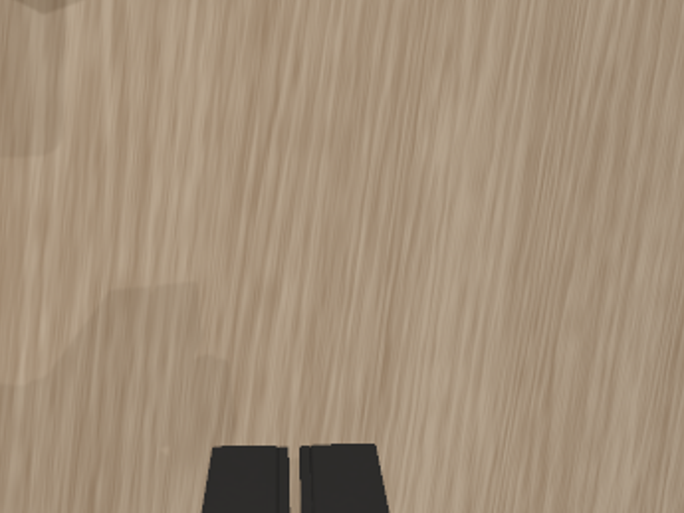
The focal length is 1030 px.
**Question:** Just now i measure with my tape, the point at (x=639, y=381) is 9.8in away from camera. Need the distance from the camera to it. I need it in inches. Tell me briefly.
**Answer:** 9.8in, going by the figure you gave.

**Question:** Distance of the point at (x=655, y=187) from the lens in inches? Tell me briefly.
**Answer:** It's 9.4in away.

